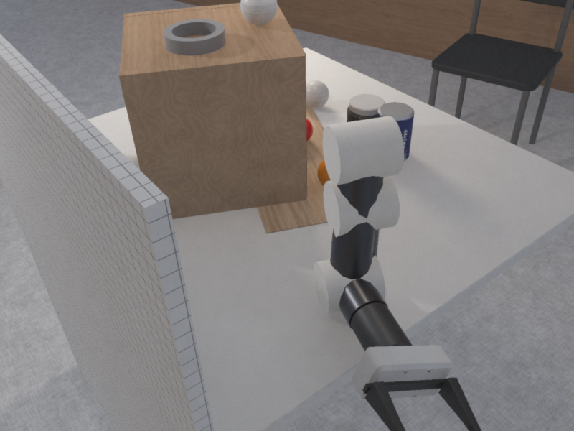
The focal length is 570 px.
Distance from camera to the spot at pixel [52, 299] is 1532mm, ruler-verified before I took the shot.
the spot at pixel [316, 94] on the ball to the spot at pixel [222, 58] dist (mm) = 465
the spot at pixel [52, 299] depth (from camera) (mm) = 1532
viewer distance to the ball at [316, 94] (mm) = 1358
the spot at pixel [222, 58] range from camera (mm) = 929
